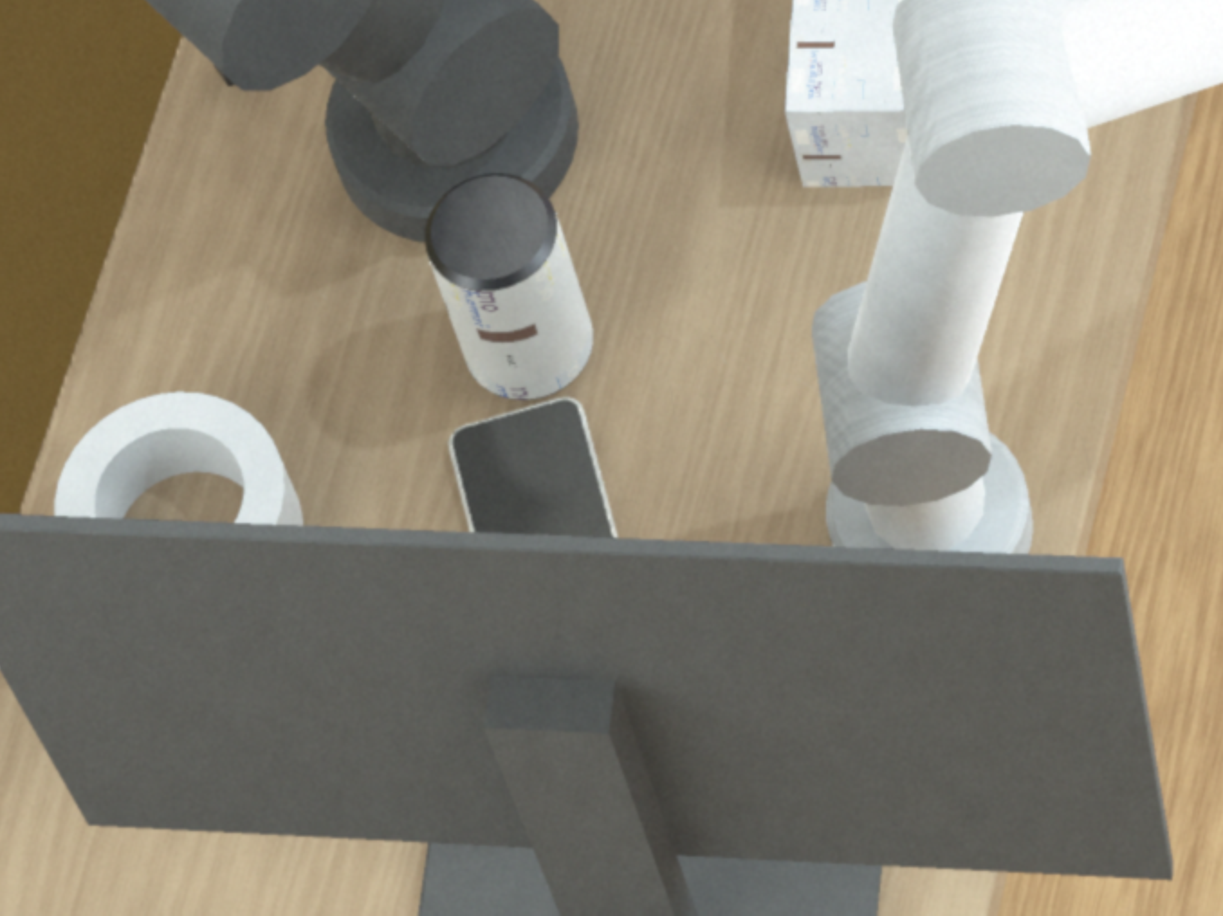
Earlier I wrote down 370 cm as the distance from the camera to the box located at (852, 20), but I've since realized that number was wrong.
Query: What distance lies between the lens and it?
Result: about 284 cm
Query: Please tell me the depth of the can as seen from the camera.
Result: about 274 cm
